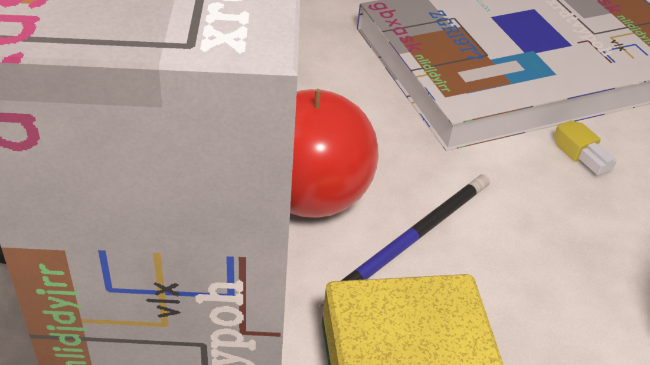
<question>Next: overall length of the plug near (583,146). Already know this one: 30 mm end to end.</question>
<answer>30 mm.</answer>
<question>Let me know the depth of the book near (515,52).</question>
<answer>399 mm.</answer>
